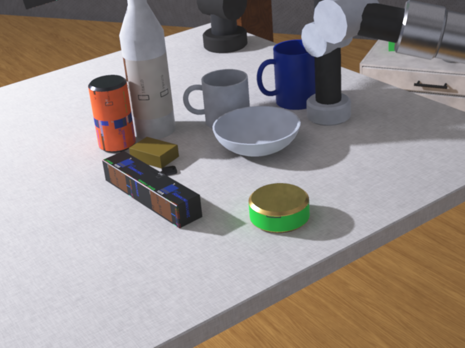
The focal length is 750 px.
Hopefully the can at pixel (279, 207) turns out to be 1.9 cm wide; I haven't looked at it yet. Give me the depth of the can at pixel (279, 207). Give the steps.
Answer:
Physical size ≈ 8.2 cm
Endpoints: (249, 209), (309, 206)
Size in pixels = √((309 − 249)² + (209 − 206)²) = 60 px
Distance from the camera = focal length × physical size ÷ size in pixels = 750 × 8.2 ÷ 60 = 102.5 cm
